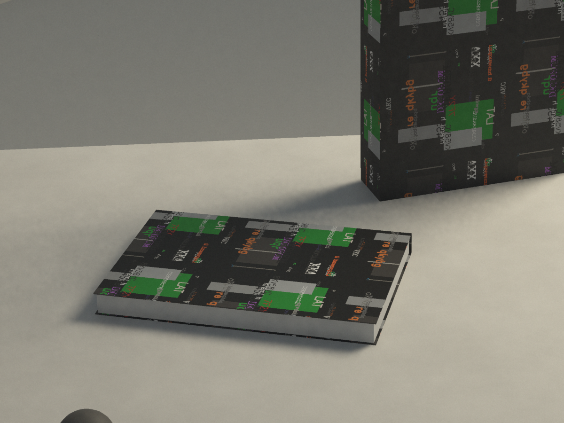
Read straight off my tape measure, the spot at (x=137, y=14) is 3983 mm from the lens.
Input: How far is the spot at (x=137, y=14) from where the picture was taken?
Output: 3983 mm
